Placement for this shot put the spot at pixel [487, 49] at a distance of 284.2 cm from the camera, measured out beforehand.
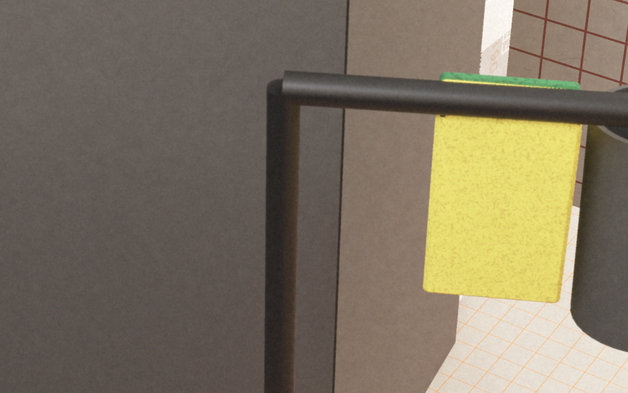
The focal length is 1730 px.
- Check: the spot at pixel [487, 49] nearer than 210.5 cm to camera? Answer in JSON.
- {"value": false}
